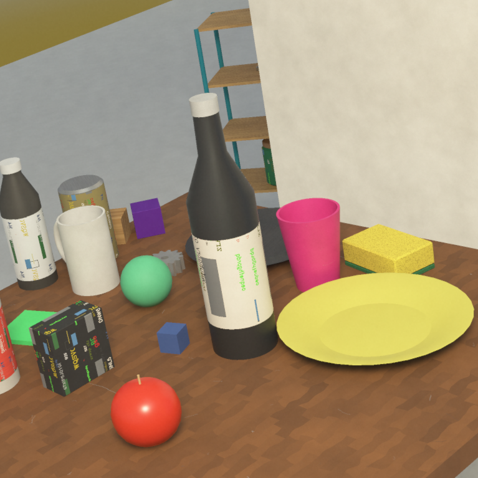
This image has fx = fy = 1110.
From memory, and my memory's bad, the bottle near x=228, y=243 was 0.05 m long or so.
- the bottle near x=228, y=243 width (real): 0.07 m
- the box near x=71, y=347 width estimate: 0.09 m
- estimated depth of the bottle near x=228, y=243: 1.21 m
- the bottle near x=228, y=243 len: 0.31 m
